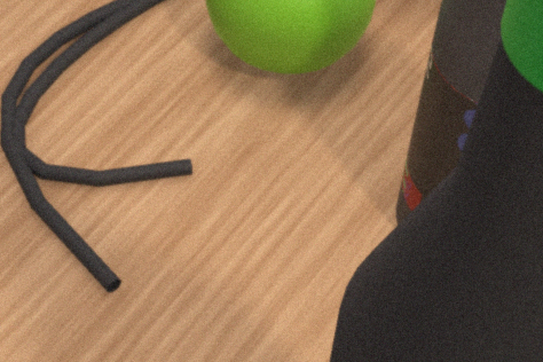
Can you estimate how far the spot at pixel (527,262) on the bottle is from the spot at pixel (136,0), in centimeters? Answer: 31.4 cm
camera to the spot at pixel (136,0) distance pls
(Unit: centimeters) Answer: 50.3 cm
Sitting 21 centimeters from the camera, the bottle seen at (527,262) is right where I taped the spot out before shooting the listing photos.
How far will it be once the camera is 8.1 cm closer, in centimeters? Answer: 12.9 cm
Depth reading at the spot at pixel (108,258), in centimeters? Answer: 42.8 cm
